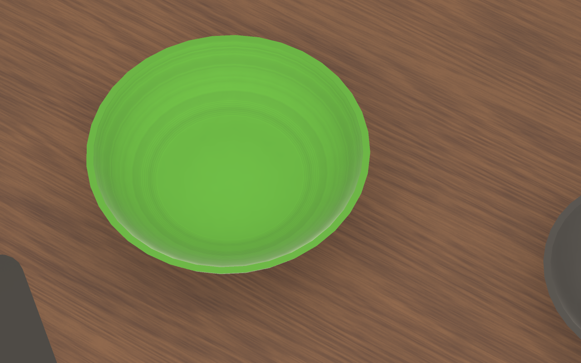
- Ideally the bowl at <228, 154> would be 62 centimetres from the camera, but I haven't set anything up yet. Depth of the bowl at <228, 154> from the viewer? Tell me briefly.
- Roughly 69.5 centimetres from the viewpoint.
